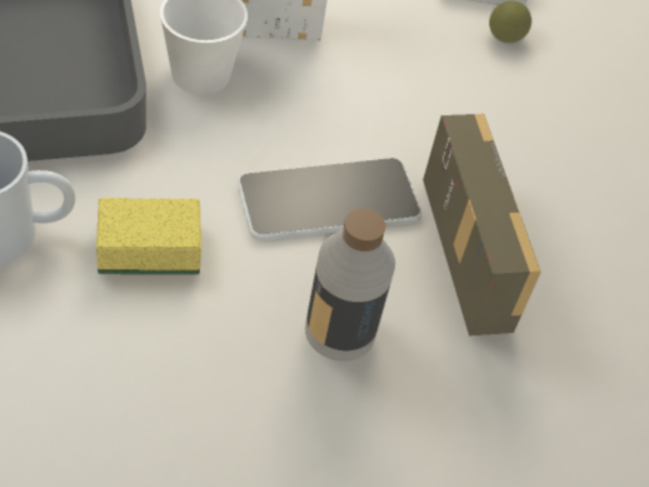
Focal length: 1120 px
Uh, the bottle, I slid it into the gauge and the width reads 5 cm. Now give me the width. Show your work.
Physical span = 5.0 cm (given)
There's nothing to calculate: the width is 5.0 cm.
